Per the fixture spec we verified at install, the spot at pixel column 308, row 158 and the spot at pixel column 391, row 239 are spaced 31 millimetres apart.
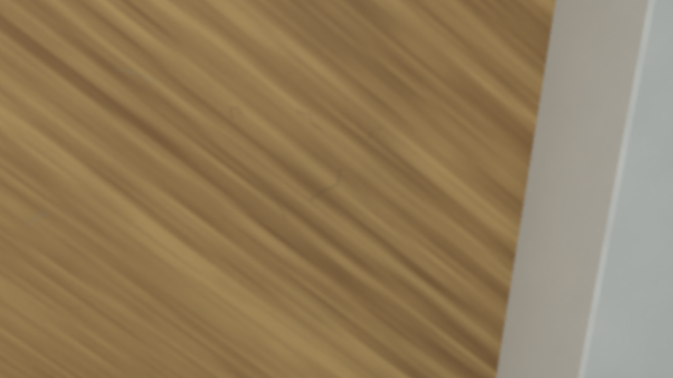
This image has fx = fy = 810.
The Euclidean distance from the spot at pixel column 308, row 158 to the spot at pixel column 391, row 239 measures 31 millimetres.
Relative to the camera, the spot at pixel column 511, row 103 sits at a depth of 208 millimetres.
